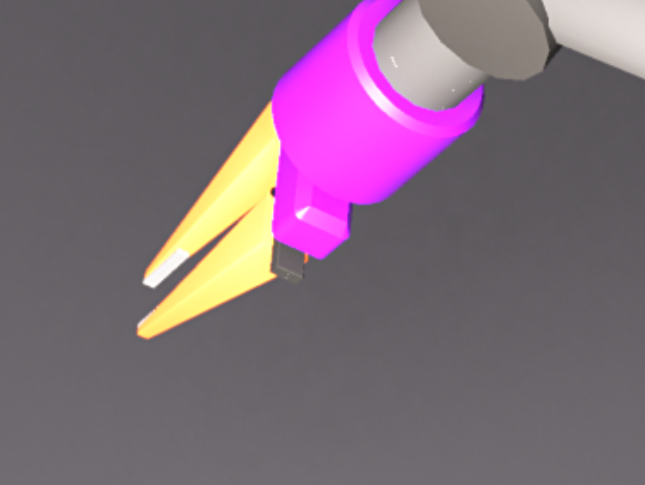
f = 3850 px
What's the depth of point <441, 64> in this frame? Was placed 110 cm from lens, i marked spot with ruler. Depth: 110 cm.
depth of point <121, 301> It's 149 cm away.
